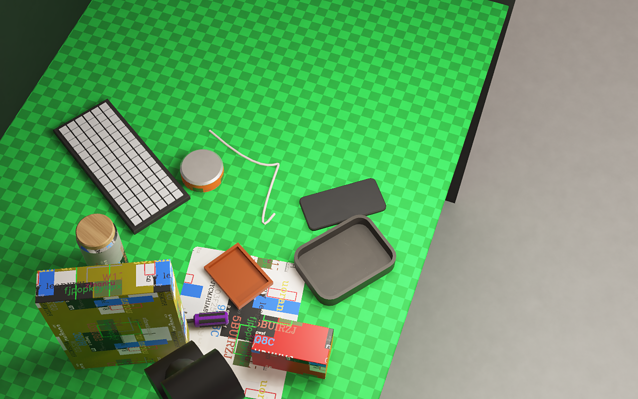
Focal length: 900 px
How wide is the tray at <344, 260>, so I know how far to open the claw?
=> 18 cm
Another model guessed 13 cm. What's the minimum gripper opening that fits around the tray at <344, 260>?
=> 18 cm
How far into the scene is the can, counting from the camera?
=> 176 cm
